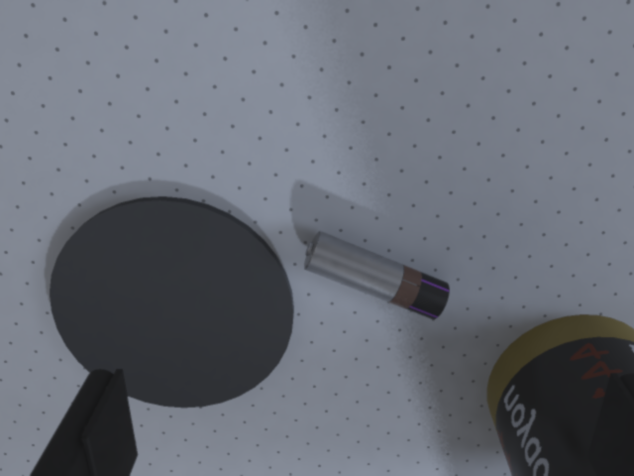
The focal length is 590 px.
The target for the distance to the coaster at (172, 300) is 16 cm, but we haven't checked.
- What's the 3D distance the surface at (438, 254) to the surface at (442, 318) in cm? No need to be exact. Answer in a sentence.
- I get 3 cm.
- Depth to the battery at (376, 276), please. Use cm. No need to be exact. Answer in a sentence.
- The camera is 20 cm from the battery at (376, 276).
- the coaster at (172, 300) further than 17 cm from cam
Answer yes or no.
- yes
